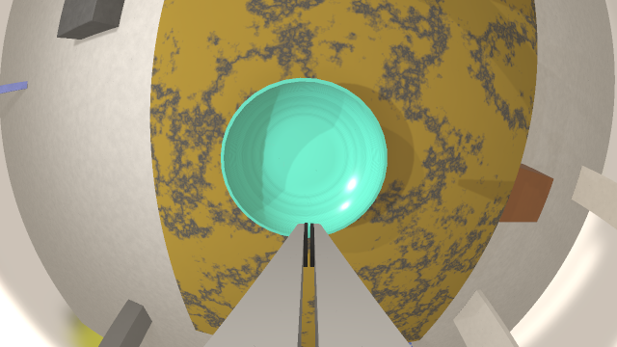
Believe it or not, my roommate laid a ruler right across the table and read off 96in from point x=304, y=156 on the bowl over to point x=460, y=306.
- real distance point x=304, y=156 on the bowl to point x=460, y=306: 96in.
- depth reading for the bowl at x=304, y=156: 8.6in.
